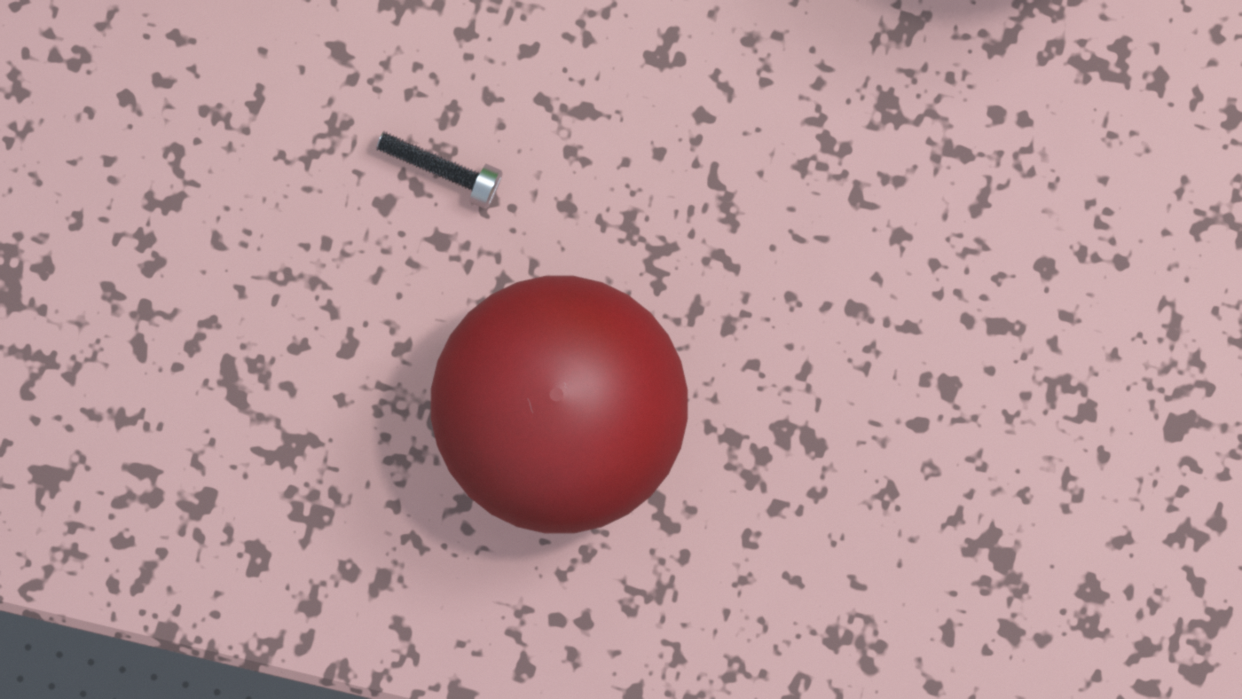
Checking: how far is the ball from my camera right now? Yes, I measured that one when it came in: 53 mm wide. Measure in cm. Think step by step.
Real size = 5.3 cm (from the question)
Edge pixels: (430, 404), (687, 404)
Size in the image = 687 − 430 = 257 px
Focal length ≈ 4890 px
Depth = focal length × real size ÷ size in the image = 4890 × 5.3 ÷ 257 = 100.8 cm
